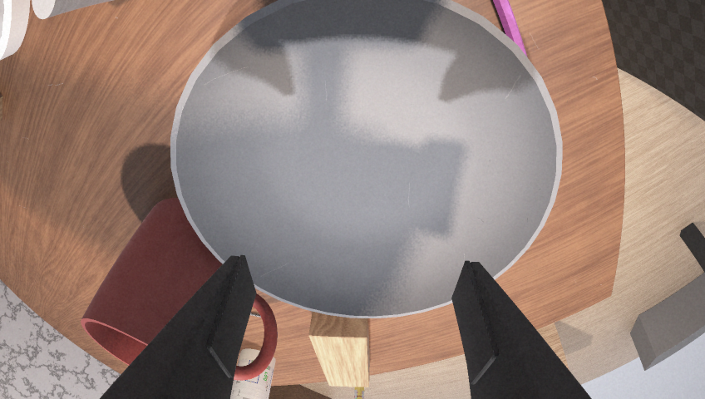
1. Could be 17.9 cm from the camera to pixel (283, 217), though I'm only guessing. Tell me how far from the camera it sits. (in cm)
about 17.7 cm
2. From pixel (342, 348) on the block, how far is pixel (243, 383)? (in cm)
about 15.6 cm
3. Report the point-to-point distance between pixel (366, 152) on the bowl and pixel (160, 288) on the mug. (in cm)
about 13.1 cm
